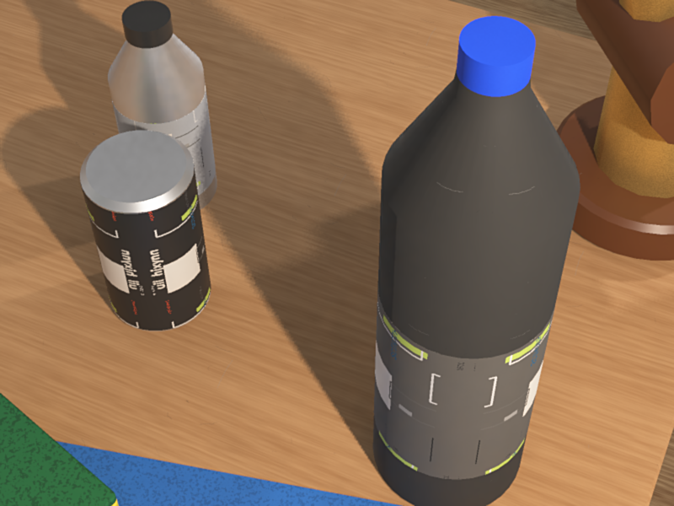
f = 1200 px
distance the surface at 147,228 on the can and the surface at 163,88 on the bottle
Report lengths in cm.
about 10.5 cm

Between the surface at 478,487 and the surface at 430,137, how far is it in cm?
about 24.5 cm

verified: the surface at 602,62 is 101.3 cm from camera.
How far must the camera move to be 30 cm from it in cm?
71.3 cm

